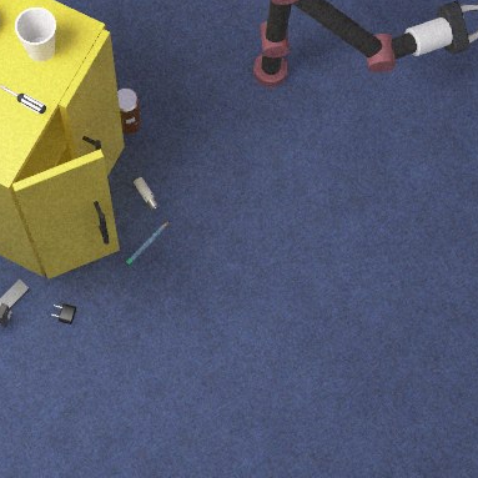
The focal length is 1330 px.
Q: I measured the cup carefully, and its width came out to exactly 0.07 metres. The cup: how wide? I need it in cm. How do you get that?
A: Actual size = 7.0 cm, as given
So the width is 7.0 cm.
